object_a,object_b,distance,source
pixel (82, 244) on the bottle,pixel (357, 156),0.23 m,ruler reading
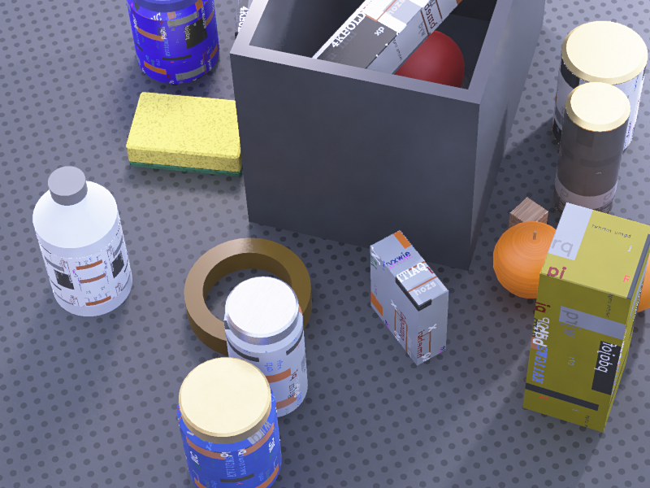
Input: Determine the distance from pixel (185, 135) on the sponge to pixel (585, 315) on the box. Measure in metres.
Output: Approx. 0.44 m
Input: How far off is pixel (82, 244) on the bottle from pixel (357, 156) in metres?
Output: 0.23 m
